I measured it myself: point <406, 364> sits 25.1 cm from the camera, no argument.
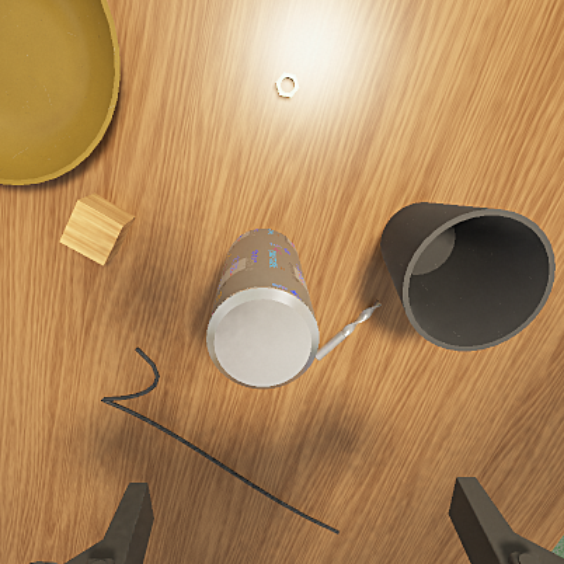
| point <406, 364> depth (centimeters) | 25.1 |
